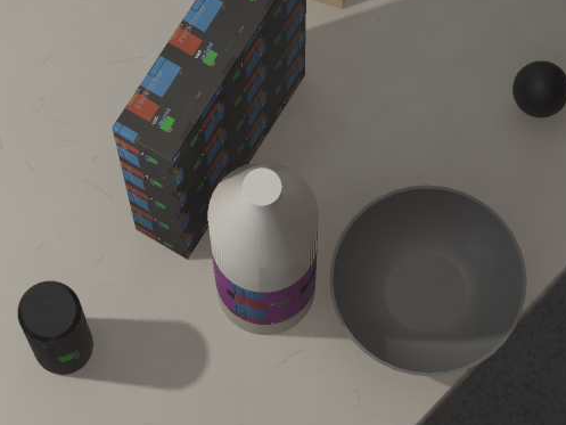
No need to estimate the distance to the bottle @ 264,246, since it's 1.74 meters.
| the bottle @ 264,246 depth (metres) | 1.74 |
